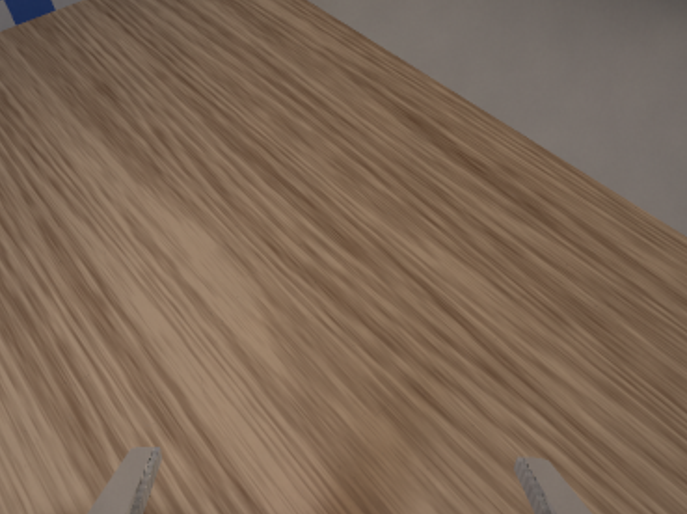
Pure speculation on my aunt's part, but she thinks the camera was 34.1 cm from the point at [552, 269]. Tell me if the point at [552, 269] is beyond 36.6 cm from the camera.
Yes

